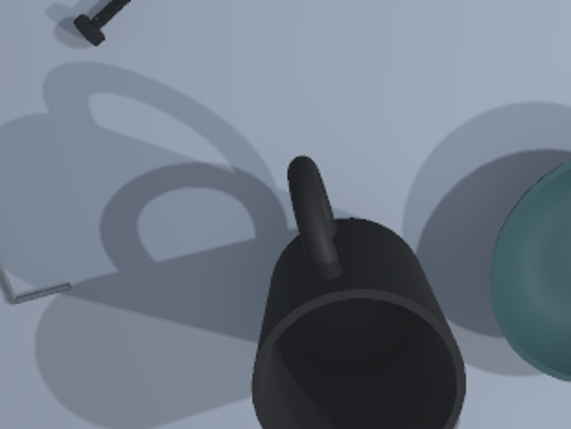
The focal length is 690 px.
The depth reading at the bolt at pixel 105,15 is 27.8 cm.
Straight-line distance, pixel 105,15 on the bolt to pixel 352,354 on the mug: 17.4 cm.
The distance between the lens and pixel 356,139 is 29.2 cm.
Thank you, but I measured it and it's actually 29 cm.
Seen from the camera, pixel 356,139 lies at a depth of 29 cm.
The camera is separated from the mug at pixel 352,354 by 30.8 cm.
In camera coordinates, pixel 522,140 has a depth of 28.7 cm.
